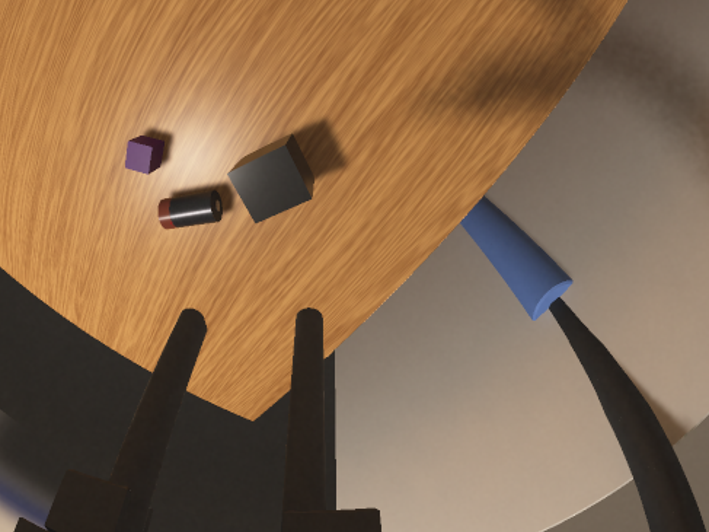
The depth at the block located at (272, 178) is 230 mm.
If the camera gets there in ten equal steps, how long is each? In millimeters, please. 23 mm
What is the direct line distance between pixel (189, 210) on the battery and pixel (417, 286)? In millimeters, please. 470 mm
